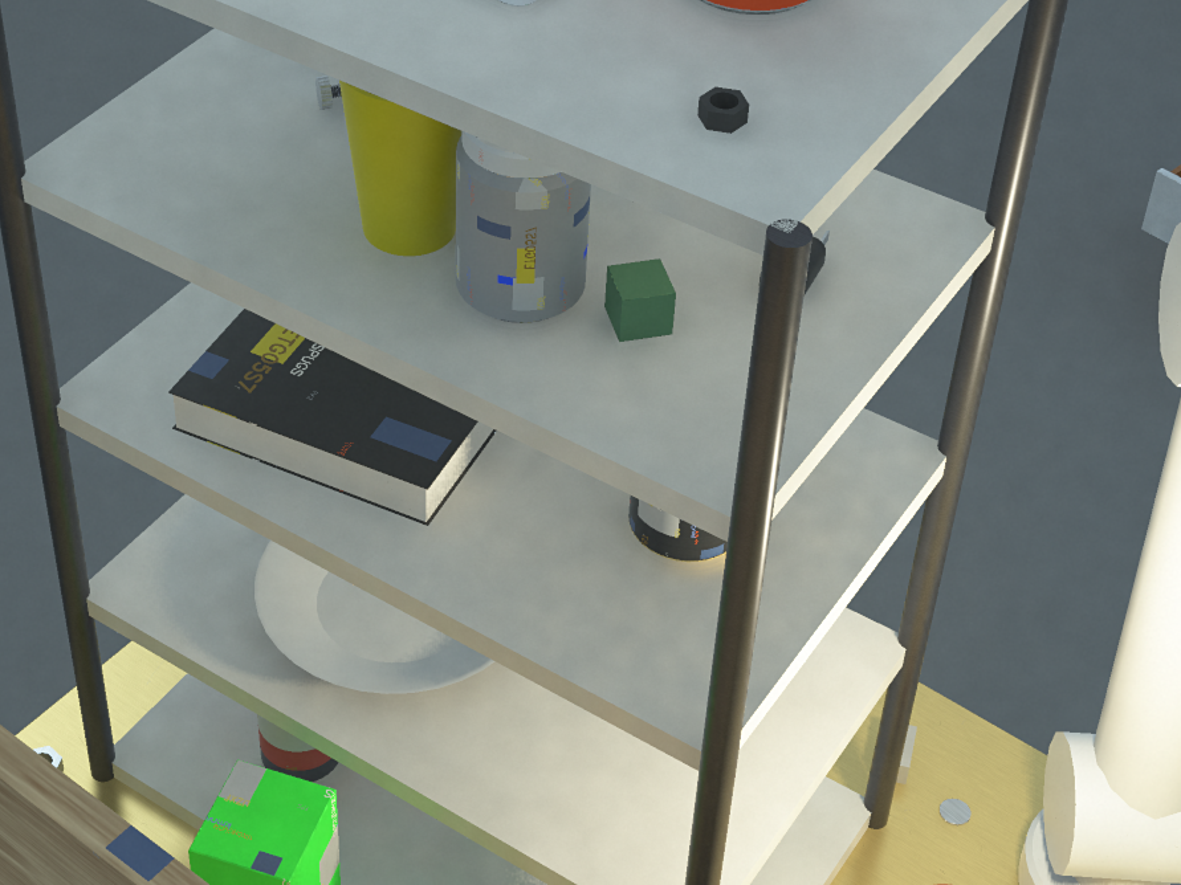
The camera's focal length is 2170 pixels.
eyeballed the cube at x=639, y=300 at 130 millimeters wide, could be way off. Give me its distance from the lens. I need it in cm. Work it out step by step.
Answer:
Real span ~ 3.7 cm
Opposite edges: (604, 305), (675, 295)
Span in pixels = sqrt((675 - 604)**2 + (305 - 295)**2) = 72 px
Depth = focal length * real span / span in pixels = 2170 * 3.7 / 72 = 111.5 cm
